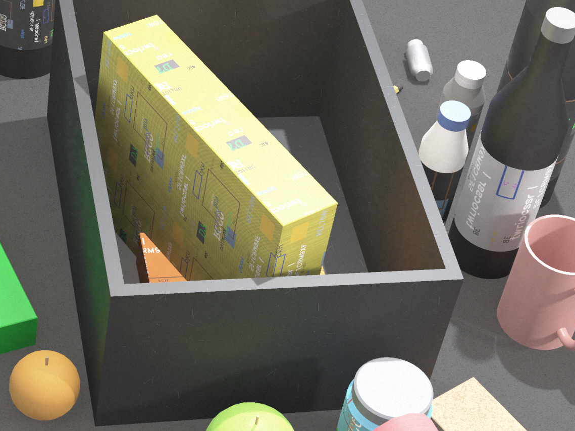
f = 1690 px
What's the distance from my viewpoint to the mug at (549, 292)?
The depth is 156 cm.
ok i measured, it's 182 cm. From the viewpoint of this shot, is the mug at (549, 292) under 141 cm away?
No
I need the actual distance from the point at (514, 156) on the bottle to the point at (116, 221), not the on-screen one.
Straight line: 45 cm.
